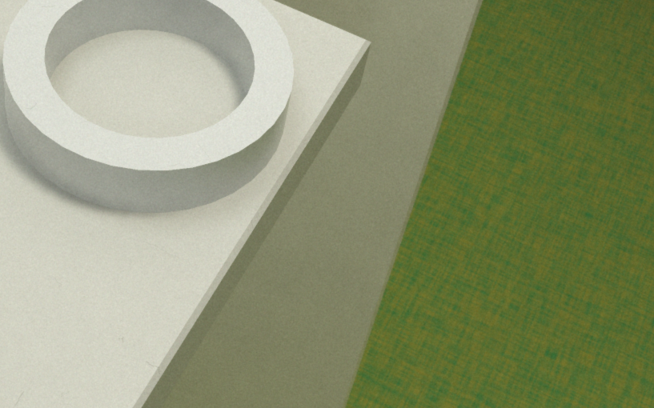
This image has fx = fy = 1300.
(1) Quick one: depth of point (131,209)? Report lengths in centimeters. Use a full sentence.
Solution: The distance from the camera to point (131,209) is 45.8 centimeters.
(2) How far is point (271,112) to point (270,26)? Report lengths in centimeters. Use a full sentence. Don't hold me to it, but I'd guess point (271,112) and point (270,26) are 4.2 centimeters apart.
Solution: A straight line from point (271,112) to point (270,26) would be 4.4 centimeters long.
